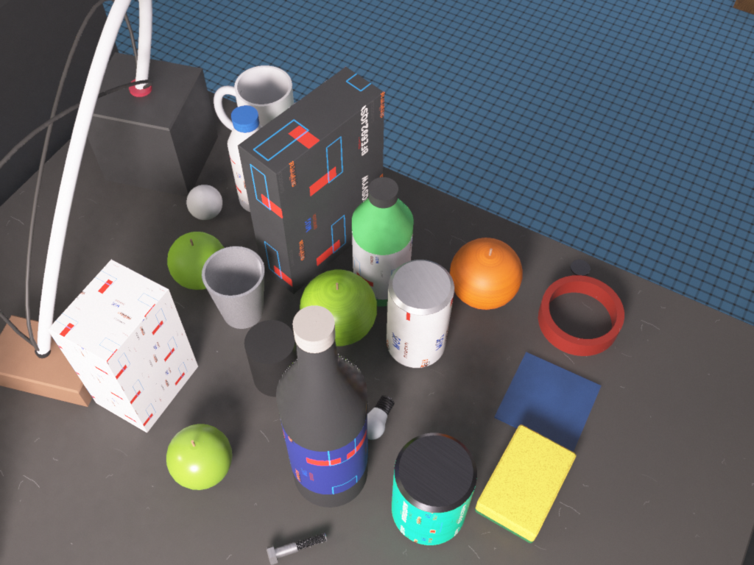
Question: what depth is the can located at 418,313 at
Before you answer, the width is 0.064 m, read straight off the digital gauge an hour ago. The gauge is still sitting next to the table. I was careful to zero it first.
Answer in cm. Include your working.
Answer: Actual size = 6.4 cm, as given
Endpoints: (387, 312), (450, 314)
Size in pixels = √((450 - 387)² + (314 - 312)²) = 63 px
Focal length ≈ 820 px
Distance = focal length · actual size / size in pixels = 820 · 6.4 / 63 = 83.3 cm
